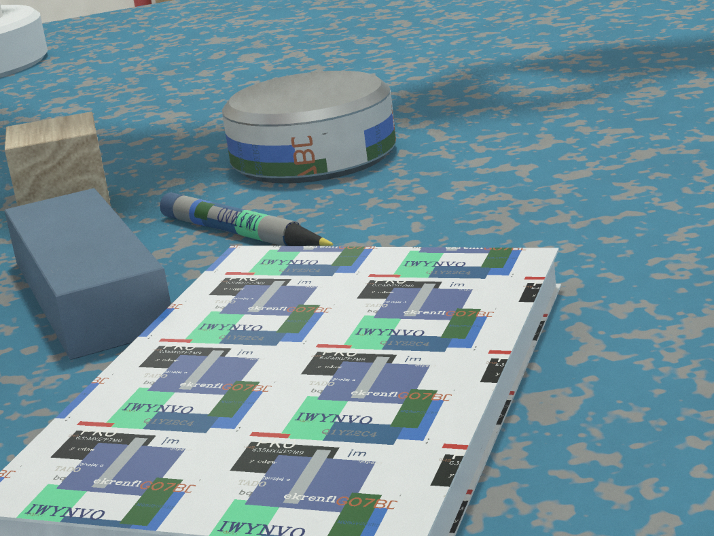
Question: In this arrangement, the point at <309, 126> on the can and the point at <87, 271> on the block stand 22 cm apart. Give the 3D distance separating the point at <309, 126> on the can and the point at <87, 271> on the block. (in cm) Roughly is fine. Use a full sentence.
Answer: The 3D distance between the point at <309, 126> on the can and the point at <87, 271> on the block comes to 22 cm.

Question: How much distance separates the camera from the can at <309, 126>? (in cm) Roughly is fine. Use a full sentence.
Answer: Relative to the camera, the can at <309, 126> sits at a depth of 80 cm.

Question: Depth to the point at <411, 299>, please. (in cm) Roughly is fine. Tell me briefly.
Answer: The depth at the point at <411, 299> is 59 cm.

